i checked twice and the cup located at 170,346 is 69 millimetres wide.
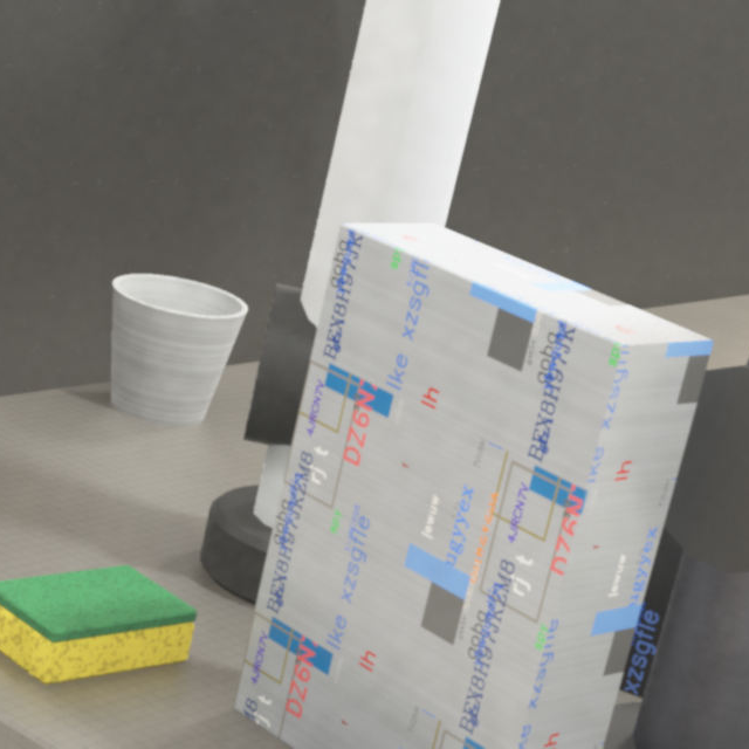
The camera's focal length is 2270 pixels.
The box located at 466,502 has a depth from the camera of 910 millimetres.
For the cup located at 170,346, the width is 69 millimetres.
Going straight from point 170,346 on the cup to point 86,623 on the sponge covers 378 millimetres.
